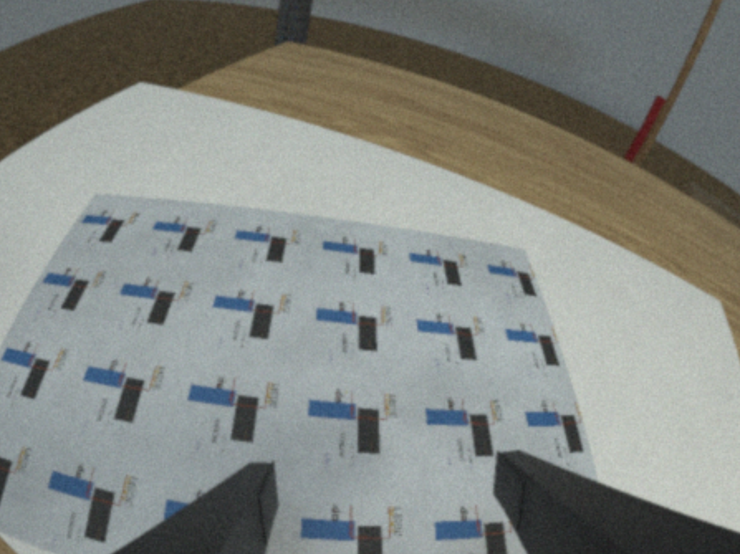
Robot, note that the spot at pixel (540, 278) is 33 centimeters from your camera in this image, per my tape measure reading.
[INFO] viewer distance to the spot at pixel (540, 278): 33 centimeters
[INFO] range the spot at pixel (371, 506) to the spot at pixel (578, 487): 11.2 centimeters
